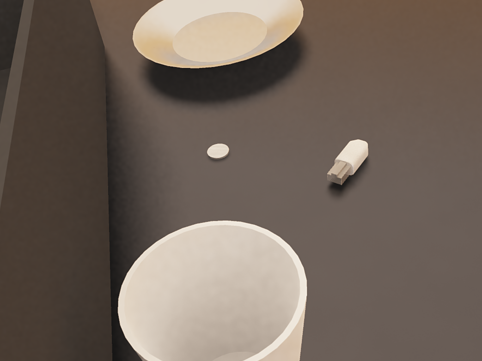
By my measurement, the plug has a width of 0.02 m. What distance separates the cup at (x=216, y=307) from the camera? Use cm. That's 41.9 cm.
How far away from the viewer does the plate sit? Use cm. 79.5 cm from the camera.
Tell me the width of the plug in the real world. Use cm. 2 cm wide.
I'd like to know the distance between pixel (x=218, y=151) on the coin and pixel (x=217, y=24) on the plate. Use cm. It comes to 24.7 cm.
